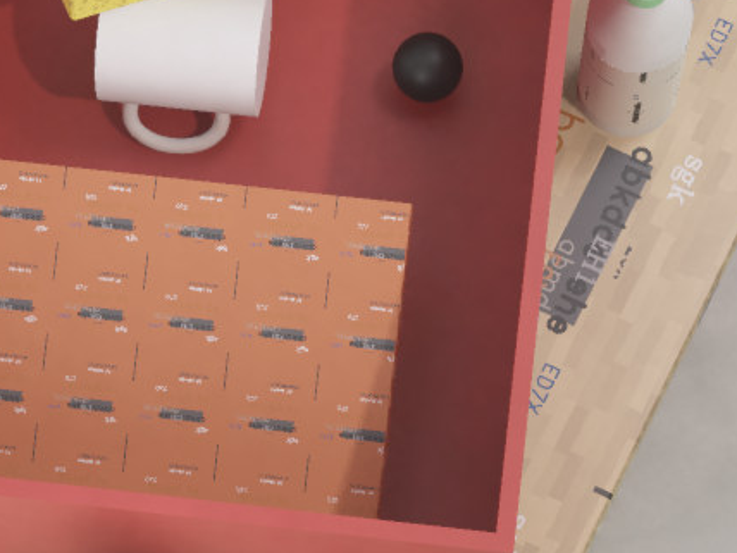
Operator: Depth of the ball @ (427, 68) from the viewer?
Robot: I'd estimate 2.05 m.
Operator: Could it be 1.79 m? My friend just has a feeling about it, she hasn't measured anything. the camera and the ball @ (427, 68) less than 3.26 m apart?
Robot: Yes.
